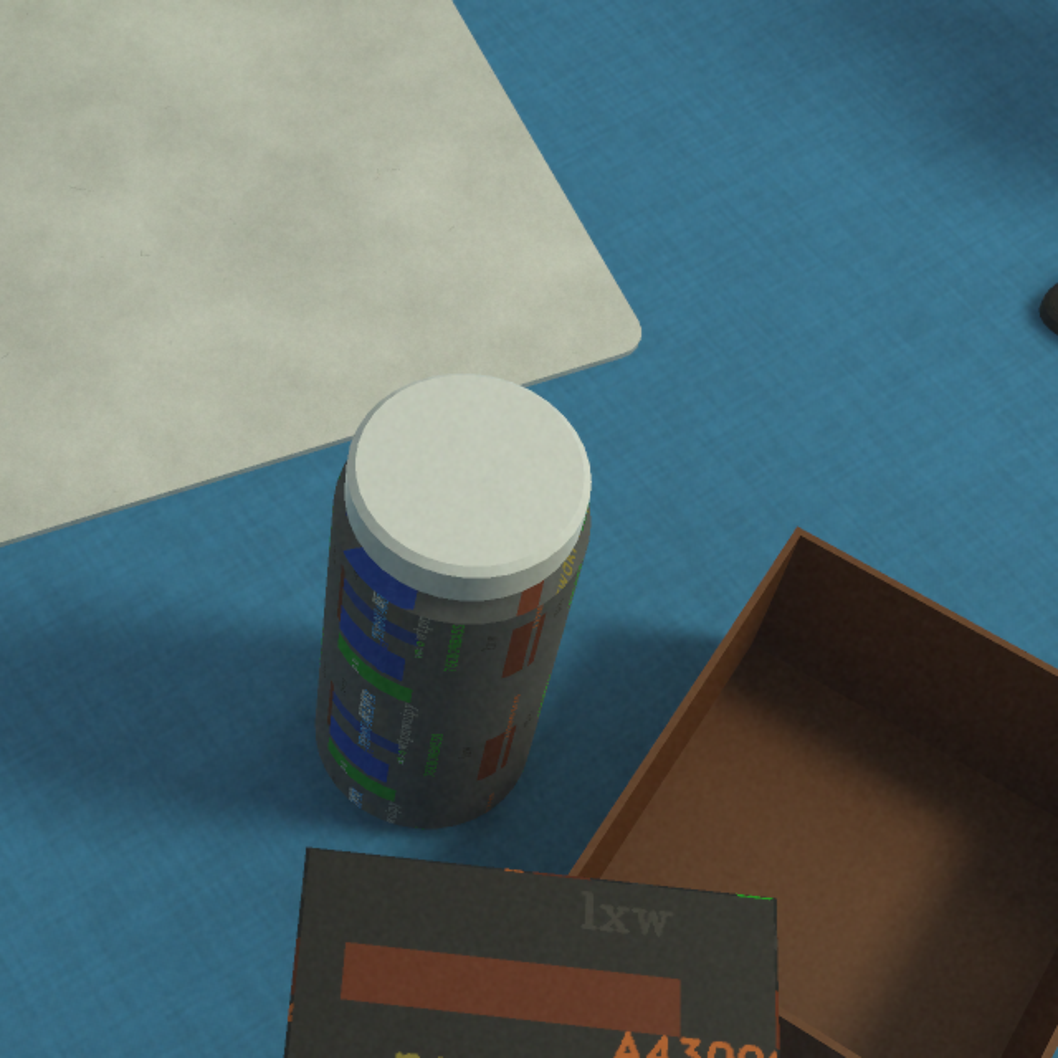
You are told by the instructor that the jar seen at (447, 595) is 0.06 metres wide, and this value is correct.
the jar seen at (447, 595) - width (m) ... 0.06
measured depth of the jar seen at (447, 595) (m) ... 0.49
